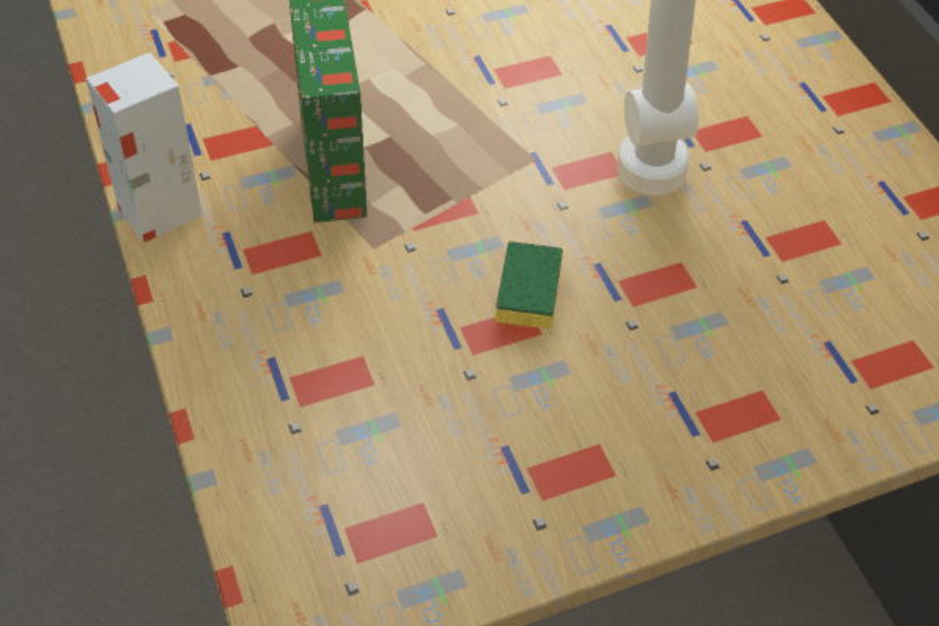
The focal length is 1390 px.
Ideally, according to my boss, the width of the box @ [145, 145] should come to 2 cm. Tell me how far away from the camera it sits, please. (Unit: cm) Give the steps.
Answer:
Real size ≈ 8.9 cm
Edge pixels: (106, 157), (187, 137)
Size in pixels = √((187 - 106)² + (157 - 137)²) = 83 px
Depth = focal length × real size / size in pixels = 1390 × 8.9 / 83 = 149.0 cm
